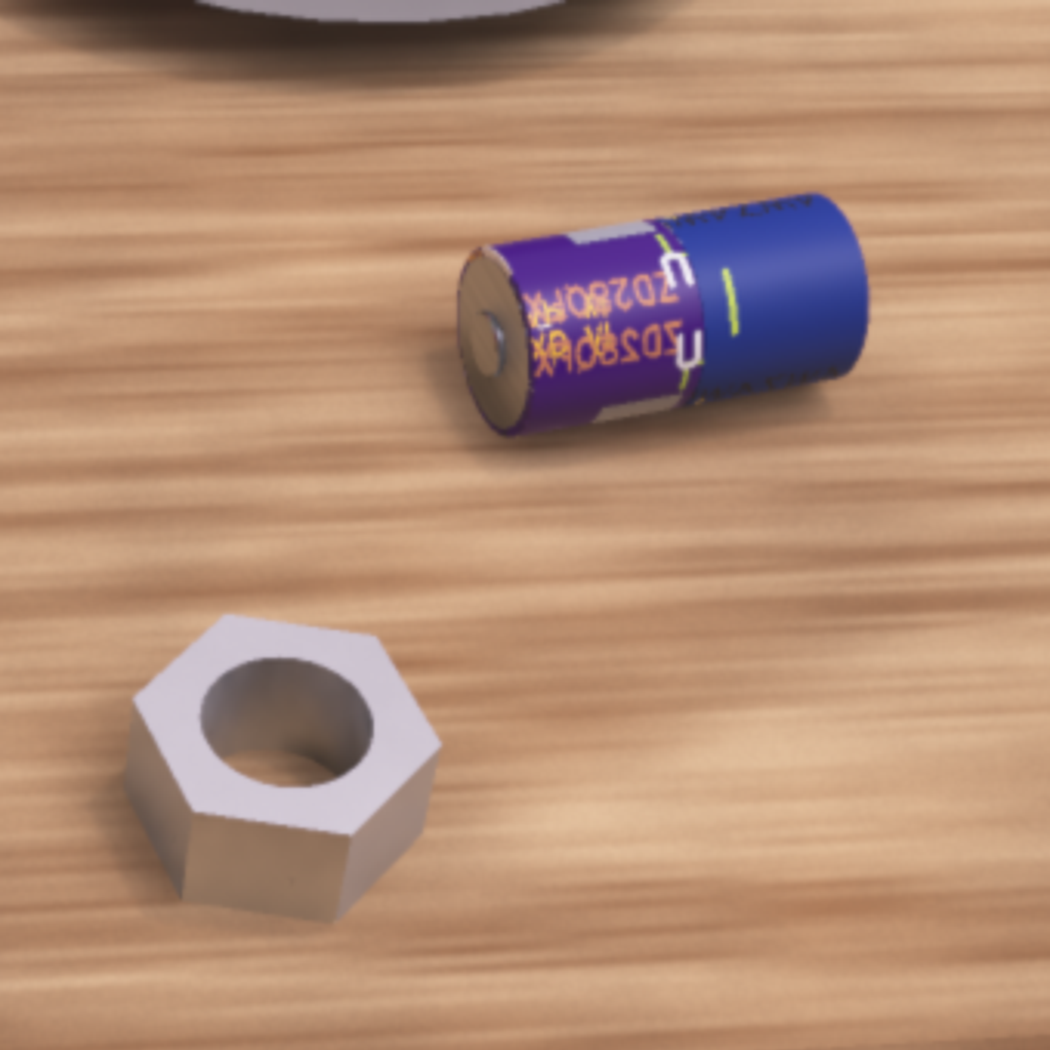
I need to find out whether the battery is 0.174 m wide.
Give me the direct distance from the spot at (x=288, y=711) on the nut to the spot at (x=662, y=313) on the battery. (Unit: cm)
8 cm
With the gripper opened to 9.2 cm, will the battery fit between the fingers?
yes
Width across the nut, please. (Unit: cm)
3.6 cm
